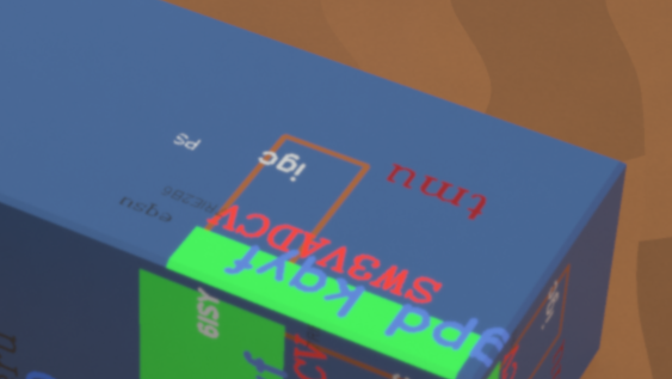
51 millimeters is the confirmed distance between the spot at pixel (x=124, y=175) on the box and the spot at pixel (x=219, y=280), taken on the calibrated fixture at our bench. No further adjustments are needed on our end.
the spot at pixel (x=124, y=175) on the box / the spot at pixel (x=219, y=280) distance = 51 millimeters
